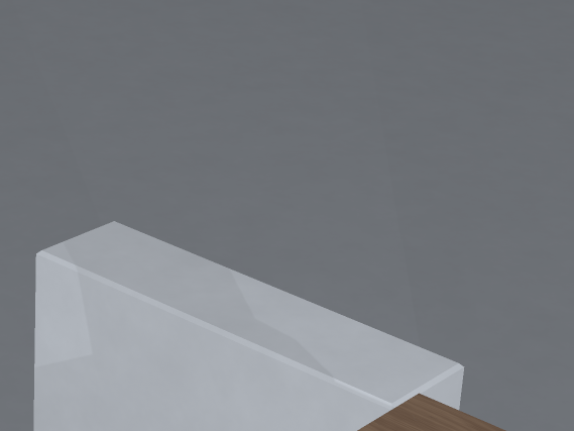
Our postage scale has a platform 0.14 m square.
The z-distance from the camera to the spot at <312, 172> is 3.35 m.
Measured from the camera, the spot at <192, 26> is 4.07 m away.
